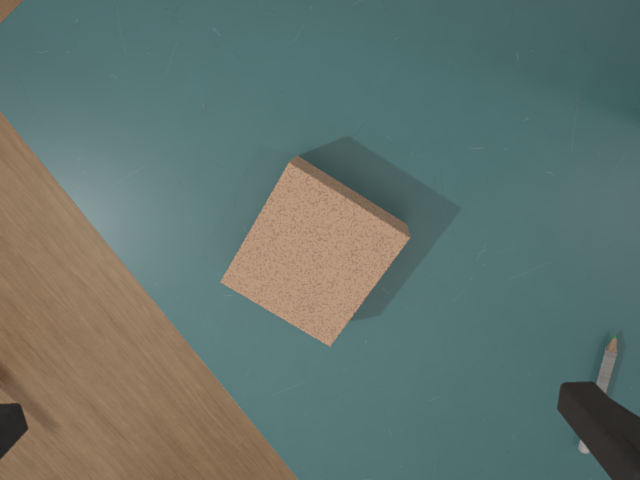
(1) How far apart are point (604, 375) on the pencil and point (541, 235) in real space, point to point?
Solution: about 146 millimetres
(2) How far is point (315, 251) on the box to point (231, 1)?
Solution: about 202 millimetres
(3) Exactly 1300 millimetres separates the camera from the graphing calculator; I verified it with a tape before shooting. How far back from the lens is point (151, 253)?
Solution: about 391 millimetres
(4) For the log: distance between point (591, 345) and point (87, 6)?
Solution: about 514 millimetres
